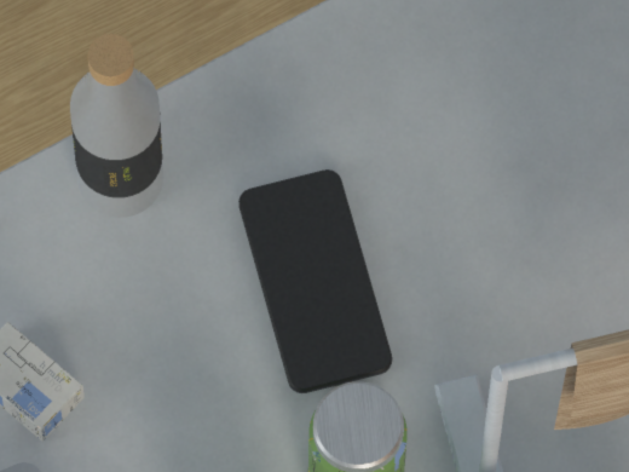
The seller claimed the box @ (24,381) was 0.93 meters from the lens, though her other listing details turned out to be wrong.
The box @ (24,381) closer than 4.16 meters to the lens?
Yes.
